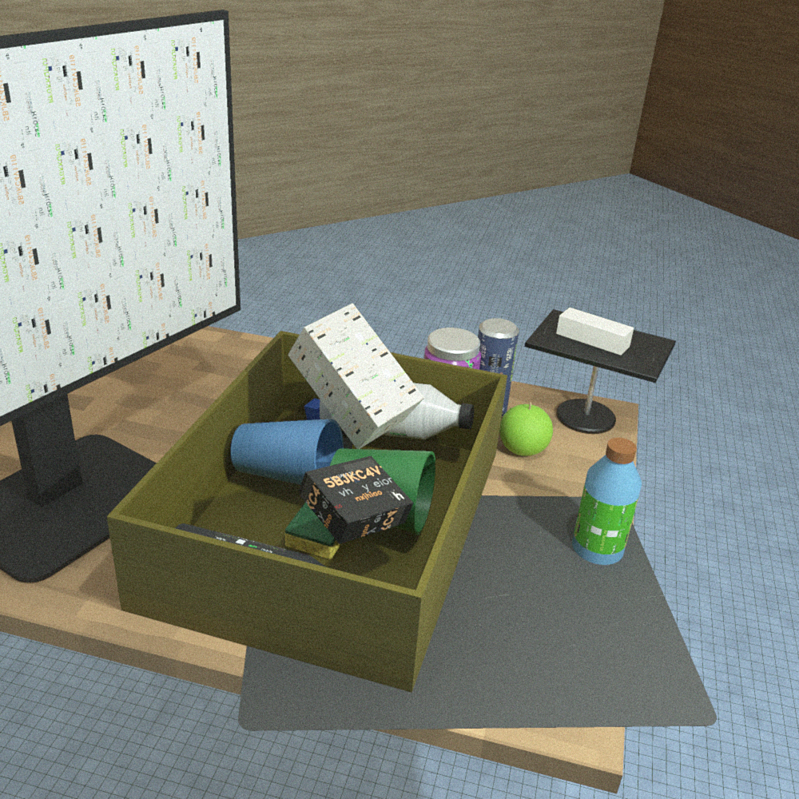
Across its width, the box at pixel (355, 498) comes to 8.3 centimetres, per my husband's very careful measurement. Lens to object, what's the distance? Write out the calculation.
True size ~ 8.3 cm (from the question)
Endpoints: (312, 511), (395, 484)
Apparent size = sqrt((395 - 312)**2 + (511 - 484)**2) = 87 px
Focal length ~ 860 px
Distance = focal length * true size / apparent size = 860 * 8.3 / 87 = 82.0 cm
